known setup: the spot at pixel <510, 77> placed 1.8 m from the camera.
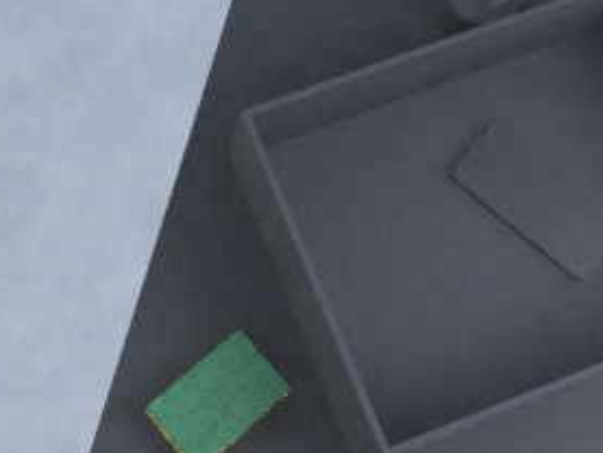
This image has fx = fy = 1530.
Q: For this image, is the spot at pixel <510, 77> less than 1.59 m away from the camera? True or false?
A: False
